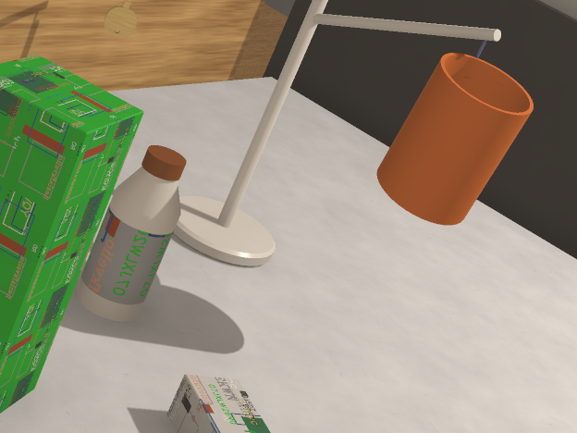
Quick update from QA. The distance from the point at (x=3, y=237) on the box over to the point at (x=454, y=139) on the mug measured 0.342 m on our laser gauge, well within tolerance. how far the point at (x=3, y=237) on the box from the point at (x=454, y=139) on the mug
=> 0.342 m
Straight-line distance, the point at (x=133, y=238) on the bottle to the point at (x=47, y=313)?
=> approximately 0.157 m
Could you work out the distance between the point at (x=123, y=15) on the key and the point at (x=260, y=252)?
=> approximately 0.24 m
